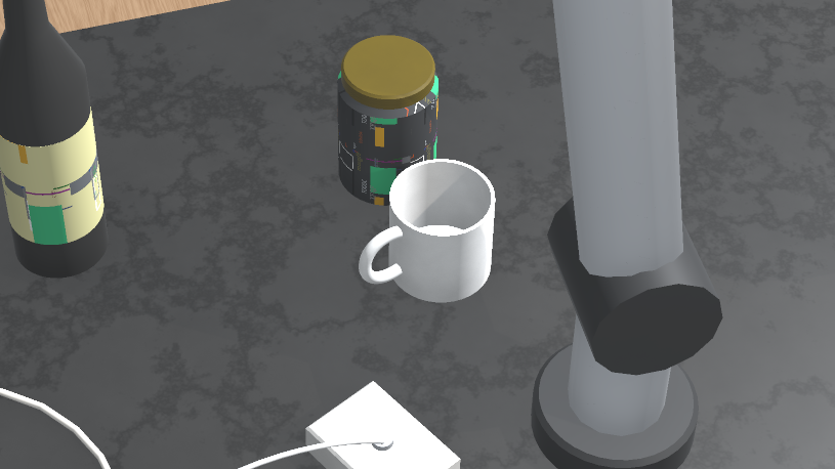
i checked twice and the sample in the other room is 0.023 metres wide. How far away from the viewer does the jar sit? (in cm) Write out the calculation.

Physical span ≈ 7.9 cm
Endpoints: (338, 120), (436, 120)
Span in pixels = 436 - 338 = 98 px
Focal length ≈ 2010 px
Distance = focal length × physical span / span in pixels = 2010 × 7.9 / 98 = 162.0 cm
